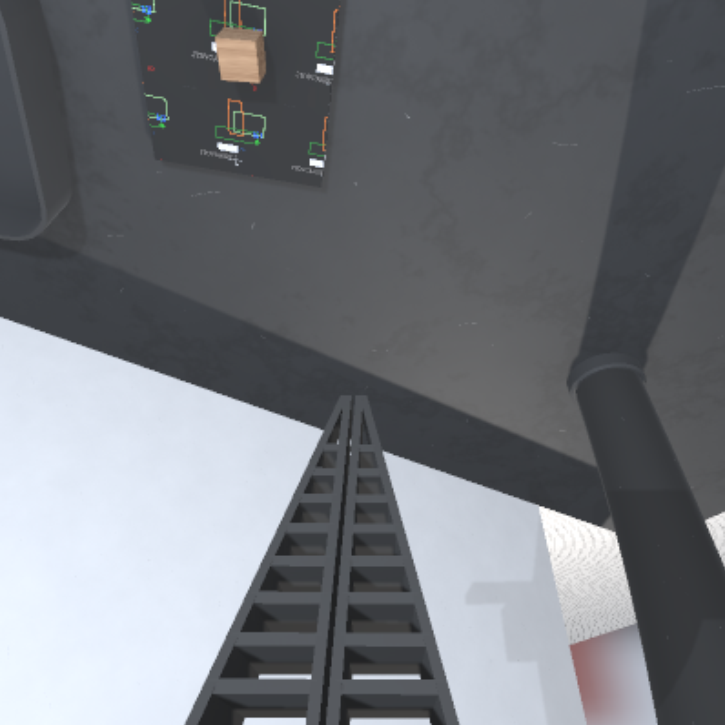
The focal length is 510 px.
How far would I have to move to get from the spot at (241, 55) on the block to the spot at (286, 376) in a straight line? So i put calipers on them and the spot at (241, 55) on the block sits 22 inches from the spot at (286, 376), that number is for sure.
22 inches.

